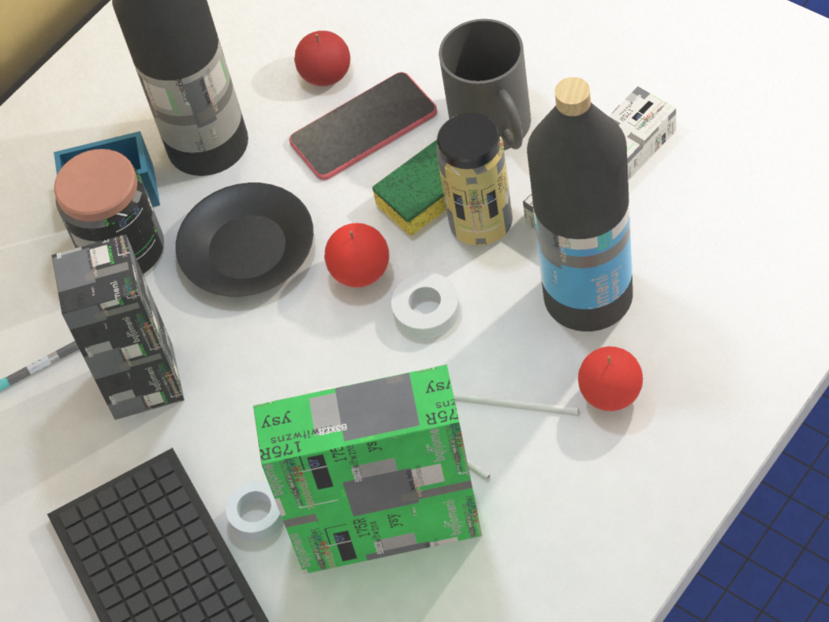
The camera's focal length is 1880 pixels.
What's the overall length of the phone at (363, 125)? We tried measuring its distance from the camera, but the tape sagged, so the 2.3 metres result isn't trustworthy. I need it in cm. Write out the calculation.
Depth: about 198.2 cm
Edges: (303, 160), (422, 90)
Span in the image = sqrt((422 - 303)^2 + (160 - 90)^2) = 138 px
True span = depth * span in the image / focal length = 198.2 * 138 / 1880 = 14.5 cm
